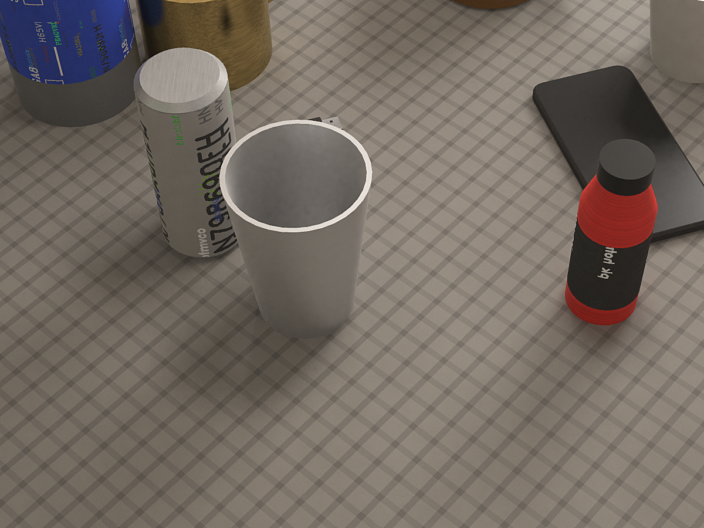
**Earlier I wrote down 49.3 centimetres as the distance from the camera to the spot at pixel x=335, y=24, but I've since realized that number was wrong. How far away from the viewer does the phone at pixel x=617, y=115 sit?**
91 centimetres

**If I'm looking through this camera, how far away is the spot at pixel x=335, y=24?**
98.6 centimetres

